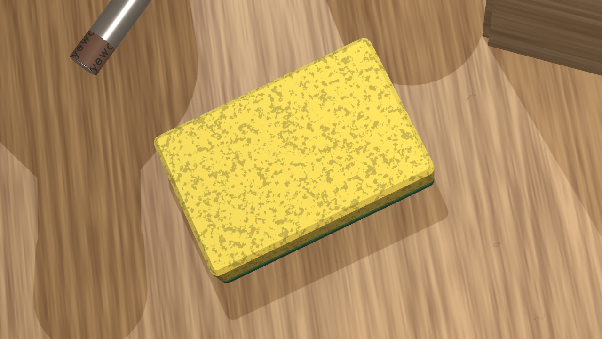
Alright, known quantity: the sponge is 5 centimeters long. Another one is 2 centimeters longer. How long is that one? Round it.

7 centimeters.

